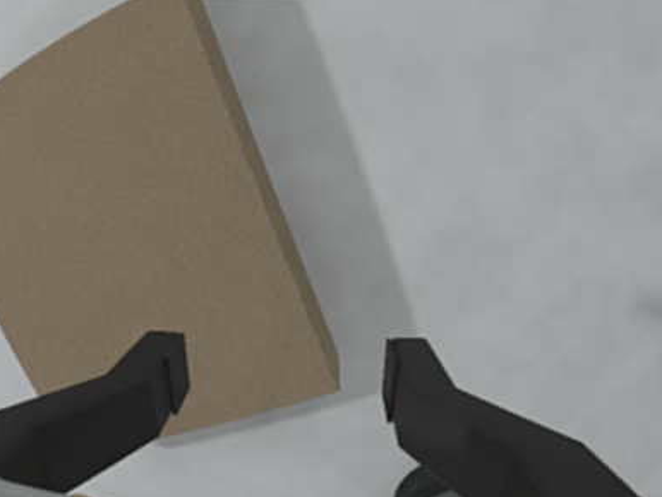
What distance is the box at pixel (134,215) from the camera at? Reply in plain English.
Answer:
The box at pixel (134,215) has a depth from the camera of 24.3 centimetres.
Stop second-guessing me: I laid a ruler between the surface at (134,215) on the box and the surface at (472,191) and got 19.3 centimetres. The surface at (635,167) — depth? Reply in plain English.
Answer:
The distance between the lens and the surface at (635,167) is 27.1 centimetres.
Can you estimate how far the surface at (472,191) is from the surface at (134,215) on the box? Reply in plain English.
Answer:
The surface at (134,215) on the box and the surface at (472,191) are 19.3 centimetres apart.
